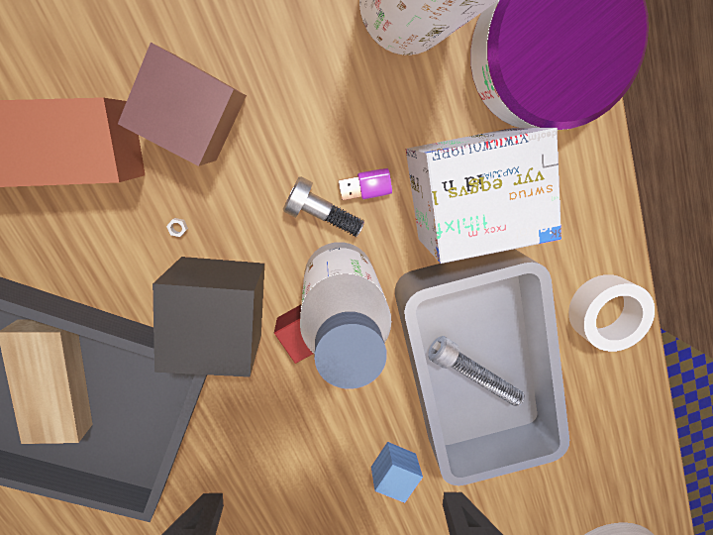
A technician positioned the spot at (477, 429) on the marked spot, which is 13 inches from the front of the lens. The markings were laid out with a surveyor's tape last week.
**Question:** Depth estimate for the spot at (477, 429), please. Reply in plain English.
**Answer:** Depth: 13 inches.

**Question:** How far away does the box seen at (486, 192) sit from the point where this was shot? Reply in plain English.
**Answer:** That's 8.8 inches.

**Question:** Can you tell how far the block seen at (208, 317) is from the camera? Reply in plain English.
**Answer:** The depth is 9.3 inches.

